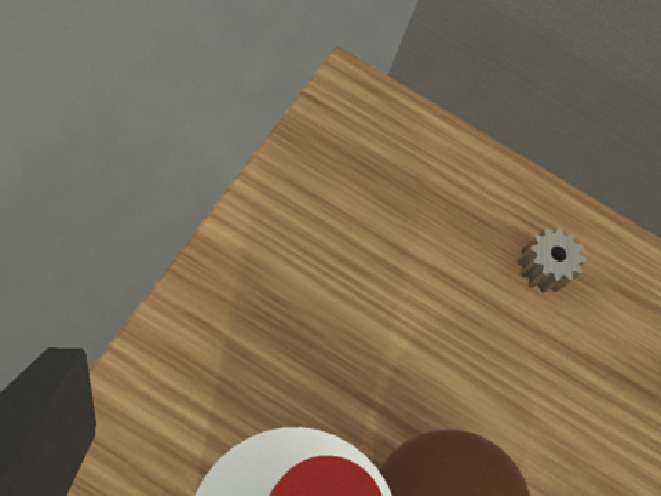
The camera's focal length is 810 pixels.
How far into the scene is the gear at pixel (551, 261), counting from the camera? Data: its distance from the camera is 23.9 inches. 23.9 inches.
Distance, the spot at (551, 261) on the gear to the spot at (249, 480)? Approximately 14.1 inches.
